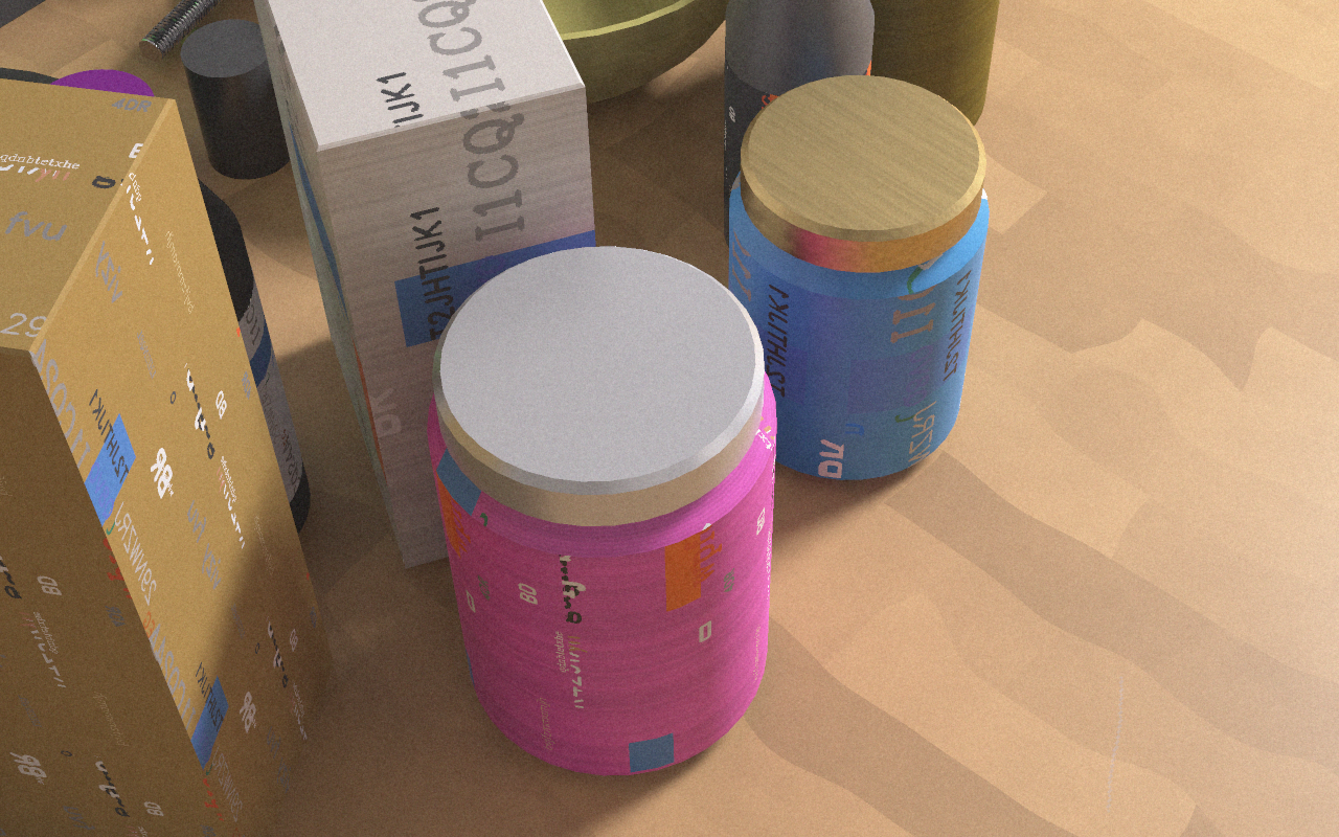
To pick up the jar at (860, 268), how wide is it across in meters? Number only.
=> 0.067
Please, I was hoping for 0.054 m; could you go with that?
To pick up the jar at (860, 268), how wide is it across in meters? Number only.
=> 0.067
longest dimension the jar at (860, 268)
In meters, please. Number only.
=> 0.114
